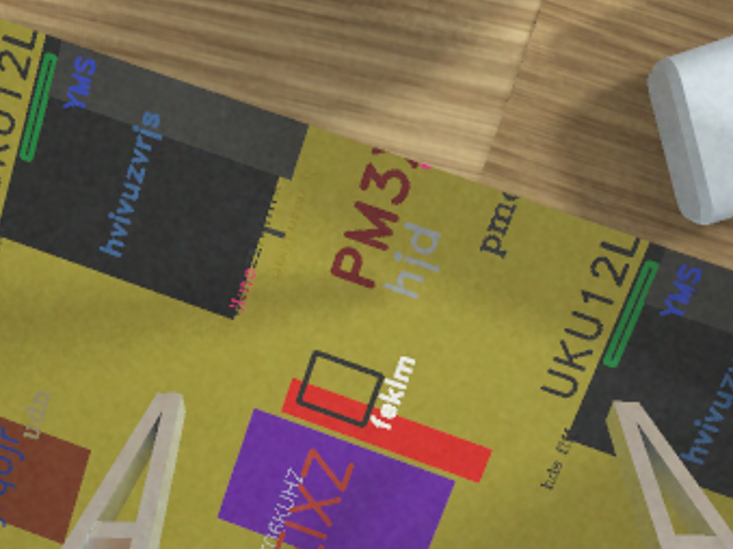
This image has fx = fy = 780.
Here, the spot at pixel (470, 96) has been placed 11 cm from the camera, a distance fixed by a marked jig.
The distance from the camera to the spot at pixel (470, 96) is 11 cm.
